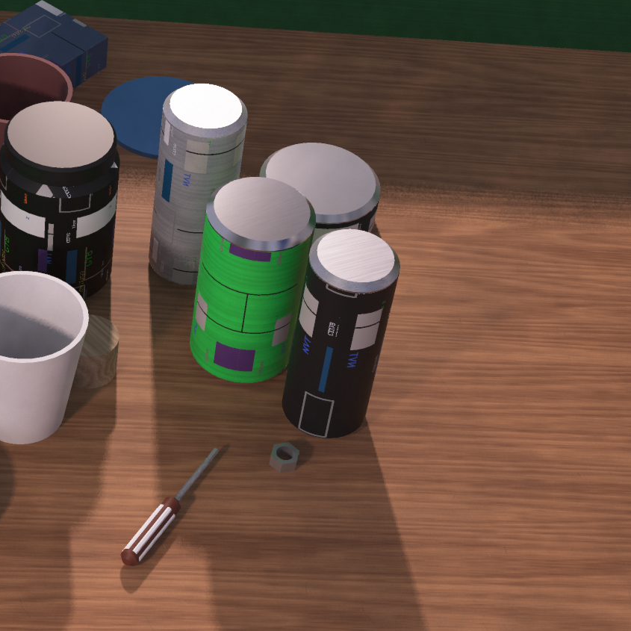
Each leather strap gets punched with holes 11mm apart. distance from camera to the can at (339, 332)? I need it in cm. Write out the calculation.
Actual size ≈ 5.2 cm
Edges: (295, 325), (382, 342)
Apparent size = √((382 − 295)² + (342 − 325)²) = 89 px
Focal length ≈ 1710 px
Depth = focal length × actual size / apparent size = 1710 × 5.2 / 89 = 99.9 cm
